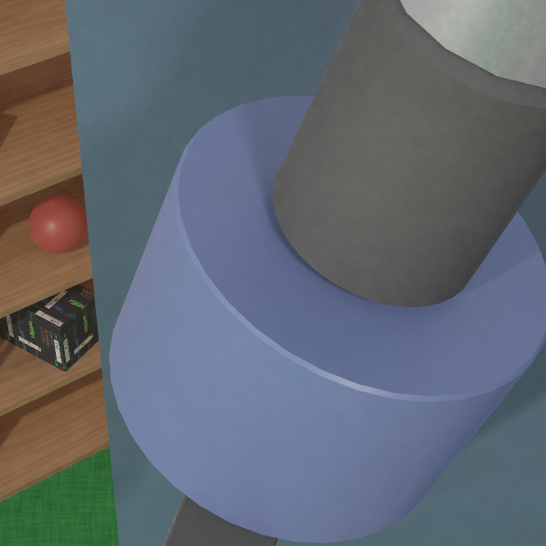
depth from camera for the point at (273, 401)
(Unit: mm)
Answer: I'd estimate 228 mm.
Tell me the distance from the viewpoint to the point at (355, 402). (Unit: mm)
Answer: Looks like 222 mm.
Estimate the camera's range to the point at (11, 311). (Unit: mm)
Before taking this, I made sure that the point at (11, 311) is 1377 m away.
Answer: That 1377 m doesn't fit this picture. I'd estimate 1377 mm.
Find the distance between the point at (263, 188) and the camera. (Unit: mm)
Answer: About 246 mm.
